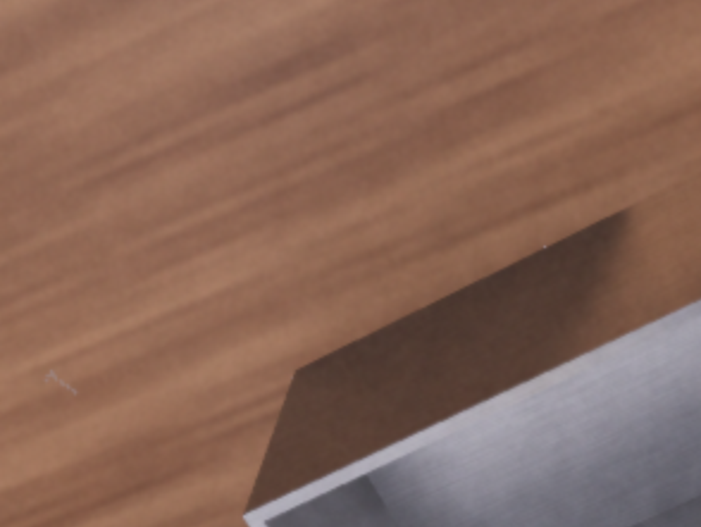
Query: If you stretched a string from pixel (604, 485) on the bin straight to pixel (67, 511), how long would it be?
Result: around 0.108 m
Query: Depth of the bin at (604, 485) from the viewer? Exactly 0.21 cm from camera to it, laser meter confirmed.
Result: About 0.21 m, going by the photo. Is 0.21 cm a typo?
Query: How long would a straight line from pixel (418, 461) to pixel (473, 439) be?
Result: around 0.012 m
